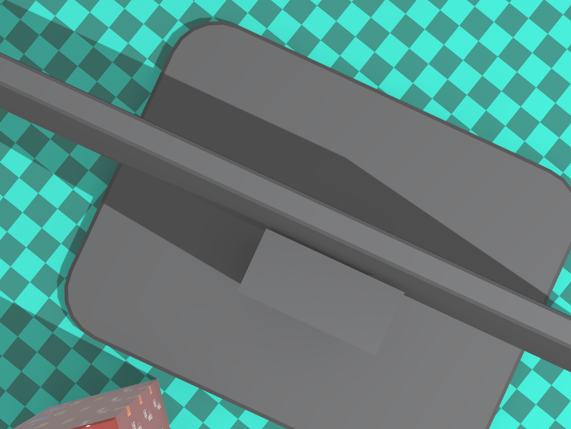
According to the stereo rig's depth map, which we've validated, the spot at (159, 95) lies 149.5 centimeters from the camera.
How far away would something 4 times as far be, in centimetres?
598 centimeters

